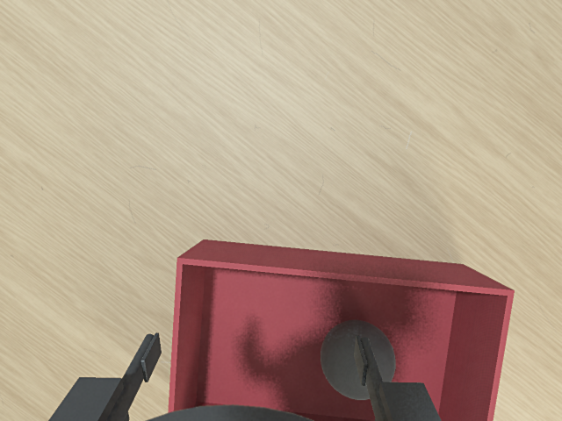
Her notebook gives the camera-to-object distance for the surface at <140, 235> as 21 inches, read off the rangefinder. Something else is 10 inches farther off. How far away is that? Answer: 31 inches.
